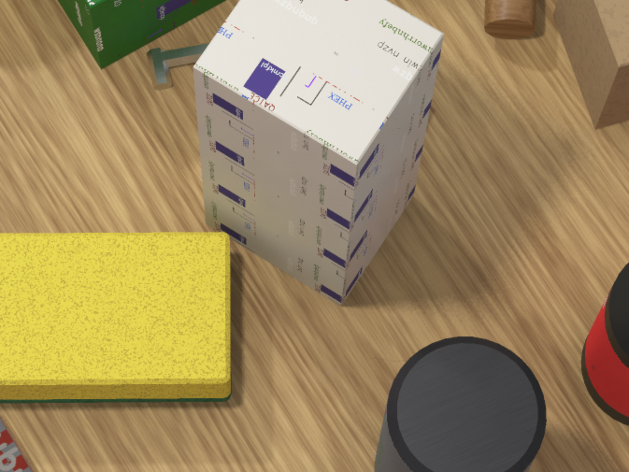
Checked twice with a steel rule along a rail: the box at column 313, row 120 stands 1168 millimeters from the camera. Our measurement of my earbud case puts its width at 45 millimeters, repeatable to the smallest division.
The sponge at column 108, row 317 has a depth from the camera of 1353 millimeters.
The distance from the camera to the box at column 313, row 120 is 1168 millimeters.
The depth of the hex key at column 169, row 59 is 1444 millimeters.
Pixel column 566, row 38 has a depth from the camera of 1450 millimeters.
